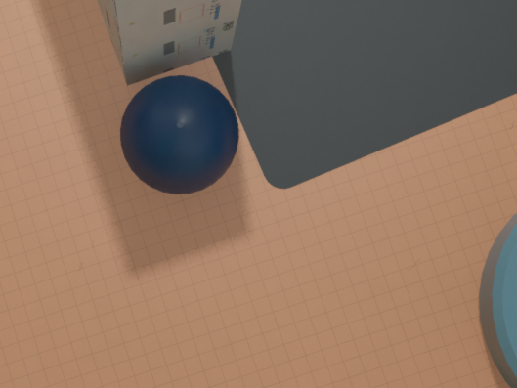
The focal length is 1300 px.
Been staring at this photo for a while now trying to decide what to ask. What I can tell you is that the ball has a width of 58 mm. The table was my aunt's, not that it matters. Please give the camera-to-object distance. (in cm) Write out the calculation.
True size ≈ 5.8 cm (from the question)
Opposite edges: (120, 134), (238, 134)
Size in pixels = 238 − 120 = 118 px
Distance = focal length × true size / size in pixels = 1300 × 5.8 / 118 = 63.9 cm
